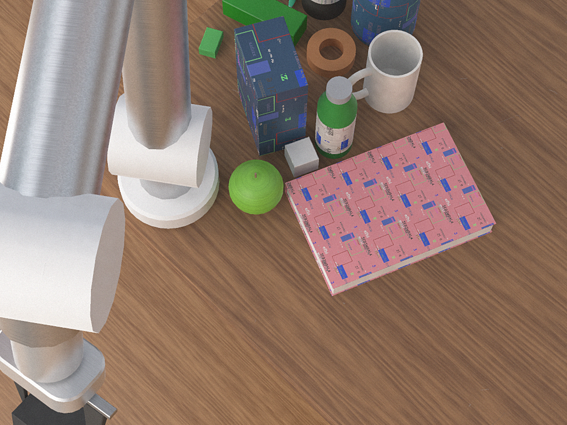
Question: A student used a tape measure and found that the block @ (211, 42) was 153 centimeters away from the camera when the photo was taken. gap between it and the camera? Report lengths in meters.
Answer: 1.53 m

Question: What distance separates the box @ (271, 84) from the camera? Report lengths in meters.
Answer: 1.35 m

